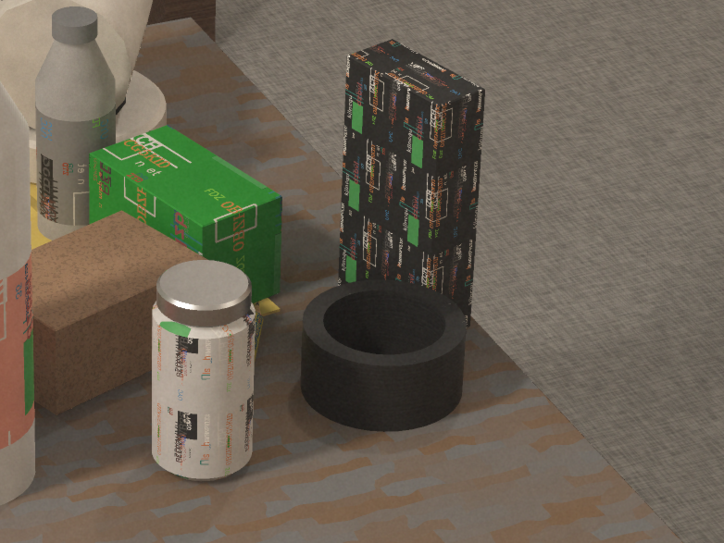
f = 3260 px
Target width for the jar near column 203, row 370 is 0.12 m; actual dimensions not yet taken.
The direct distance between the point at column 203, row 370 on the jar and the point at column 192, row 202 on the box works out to 0.21 m.
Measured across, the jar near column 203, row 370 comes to 0.06 m.
